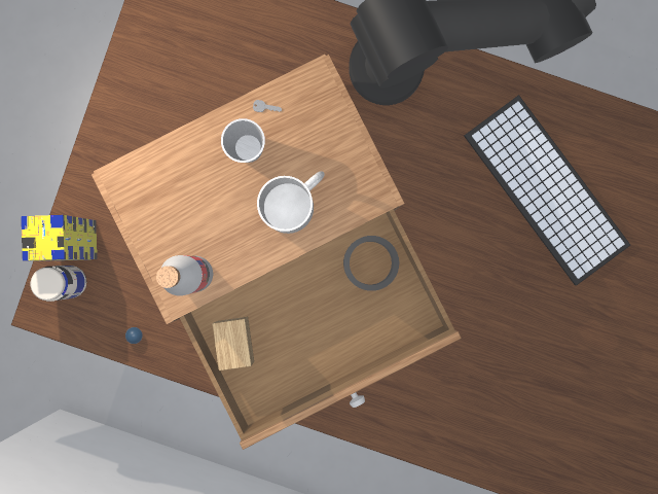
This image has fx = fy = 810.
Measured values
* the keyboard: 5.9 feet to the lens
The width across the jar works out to 0.2 feet.
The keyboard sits 5.9 feet from the camera.
